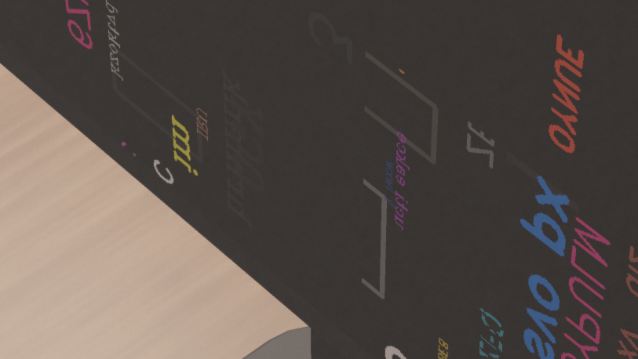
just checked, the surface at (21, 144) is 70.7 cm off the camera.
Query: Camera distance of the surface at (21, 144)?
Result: 70.7 cm from the camera.
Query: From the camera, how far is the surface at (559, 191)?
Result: Depth: 42.9 cm.
